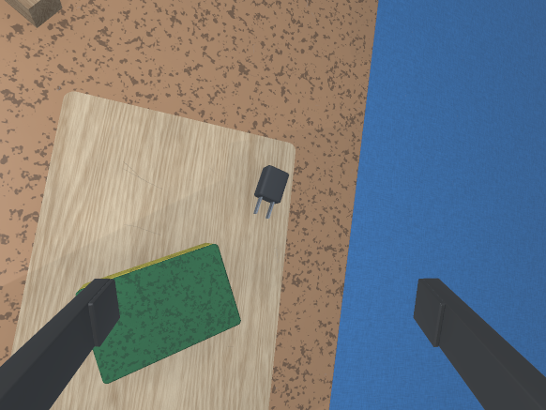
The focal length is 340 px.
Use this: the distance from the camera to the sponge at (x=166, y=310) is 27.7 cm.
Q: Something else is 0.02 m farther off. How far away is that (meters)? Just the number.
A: 0.297
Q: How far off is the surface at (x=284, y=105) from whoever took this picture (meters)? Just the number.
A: 0.381
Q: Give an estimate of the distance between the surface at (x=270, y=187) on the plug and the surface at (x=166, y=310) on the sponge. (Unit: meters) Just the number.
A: 0.151
